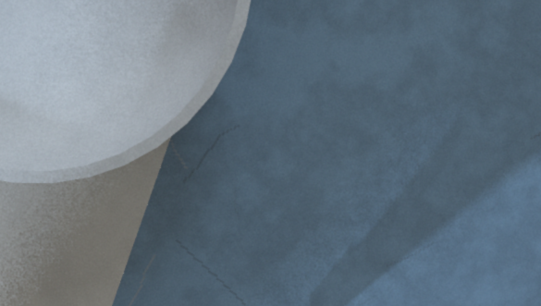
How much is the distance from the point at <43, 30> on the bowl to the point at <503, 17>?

Roughly 5.1 inches in a straight line.

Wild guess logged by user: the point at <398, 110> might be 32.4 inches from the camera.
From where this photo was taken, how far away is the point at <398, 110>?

Estimated at 6.3 inches.

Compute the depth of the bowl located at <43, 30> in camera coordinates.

5.7 inches from the camera.

